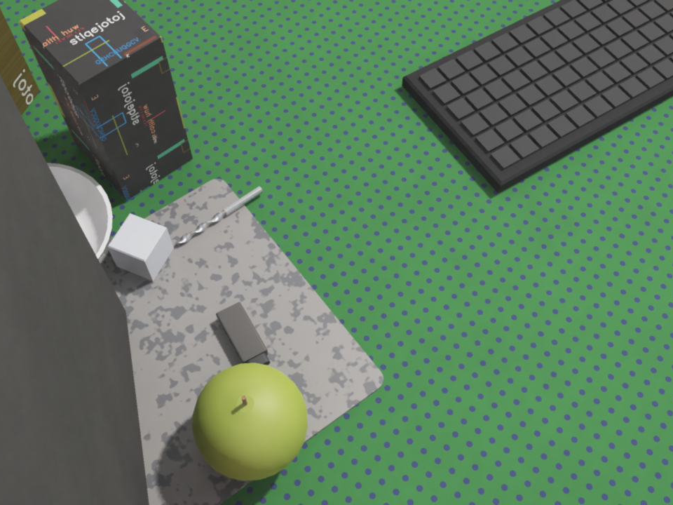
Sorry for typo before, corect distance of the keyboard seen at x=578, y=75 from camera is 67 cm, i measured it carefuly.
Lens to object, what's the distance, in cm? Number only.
67

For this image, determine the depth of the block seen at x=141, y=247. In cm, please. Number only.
55.7

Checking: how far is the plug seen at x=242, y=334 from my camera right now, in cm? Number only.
54.6

